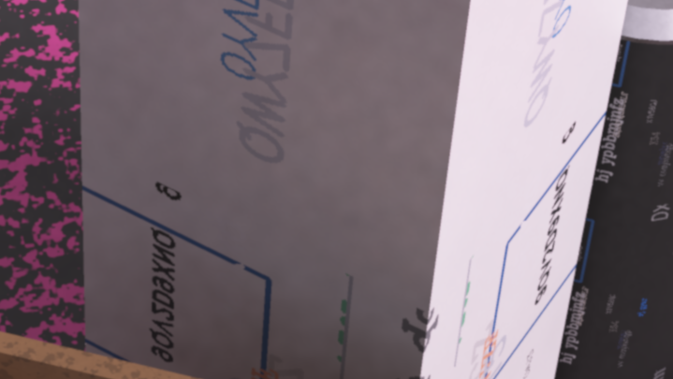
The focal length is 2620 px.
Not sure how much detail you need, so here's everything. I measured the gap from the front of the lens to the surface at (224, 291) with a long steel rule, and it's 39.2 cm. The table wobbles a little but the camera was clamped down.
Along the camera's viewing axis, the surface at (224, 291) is 39.2 cm out.
